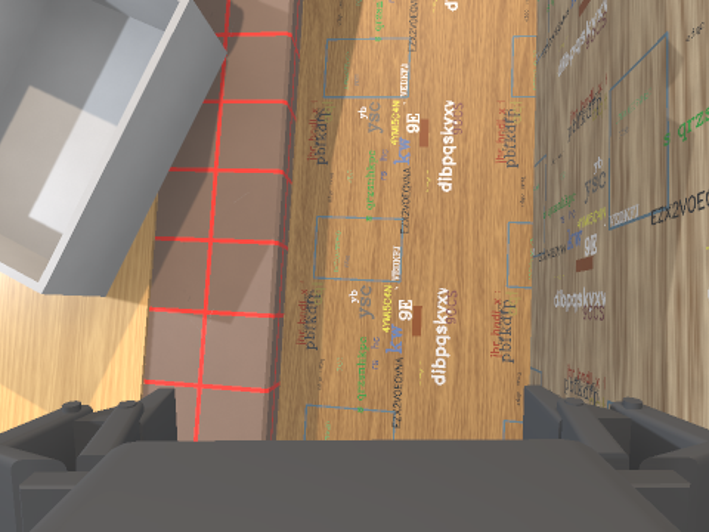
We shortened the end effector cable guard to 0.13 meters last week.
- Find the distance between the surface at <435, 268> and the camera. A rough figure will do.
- The surface at <435, 268> sits about 0.88 meters away.
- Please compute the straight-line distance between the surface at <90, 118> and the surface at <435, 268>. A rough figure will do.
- Around 0.69 meters.
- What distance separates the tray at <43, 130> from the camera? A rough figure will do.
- About 0.26 meters.
